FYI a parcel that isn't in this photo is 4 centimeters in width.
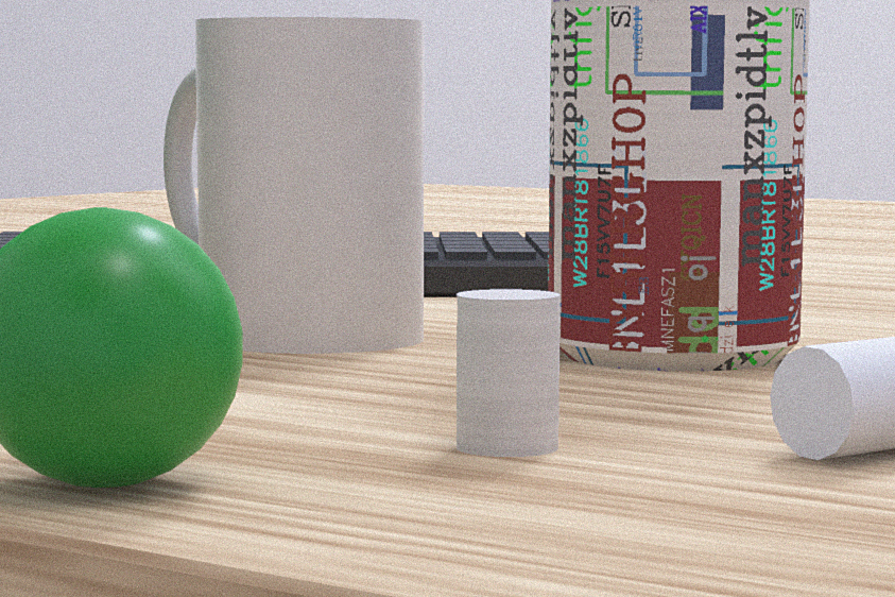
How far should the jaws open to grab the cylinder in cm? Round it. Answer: About 2 centimeters across.
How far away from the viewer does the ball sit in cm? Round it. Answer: 40 centimeters, roughly.
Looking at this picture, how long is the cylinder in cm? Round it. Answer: It's 4 centimeters long.
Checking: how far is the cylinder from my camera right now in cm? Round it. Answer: I'd say 46 centimeters.
